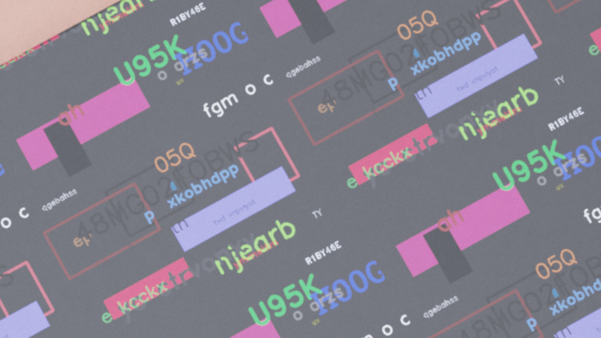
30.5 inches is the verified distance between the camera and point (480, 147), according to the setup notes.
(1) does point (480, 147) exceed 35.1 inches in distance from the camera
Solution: no
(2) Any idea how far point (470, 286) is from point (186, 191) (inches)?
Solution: 2.8
